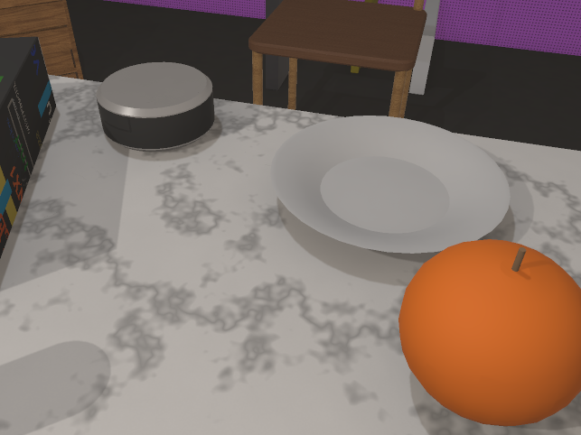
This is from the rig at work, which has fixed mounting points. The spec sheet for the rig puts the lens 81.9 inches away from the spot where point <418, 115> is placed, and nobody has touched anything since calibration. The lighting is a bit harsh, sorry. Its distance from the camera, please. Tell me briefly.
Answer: The stated value is 81.9 inches.
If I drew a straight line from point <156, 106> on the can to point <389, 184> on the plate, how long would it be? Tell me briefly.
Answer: 6.6 inches
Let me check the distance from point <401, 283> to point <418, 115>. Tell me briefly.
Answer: It comes to 73.9 inches.
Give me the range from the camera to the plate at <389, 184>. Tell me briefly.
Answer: 14.3 inches.
